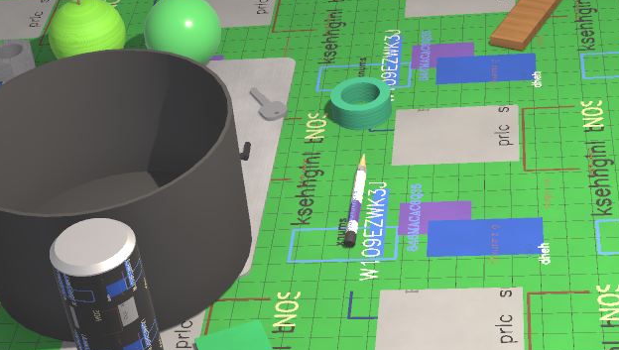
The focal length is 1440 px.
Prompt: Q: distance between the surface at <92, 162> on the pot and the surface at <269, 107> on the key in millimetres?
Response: 157

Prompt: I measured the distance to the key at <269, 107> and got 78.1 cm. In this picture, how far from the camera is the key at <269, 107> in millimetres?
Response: 781

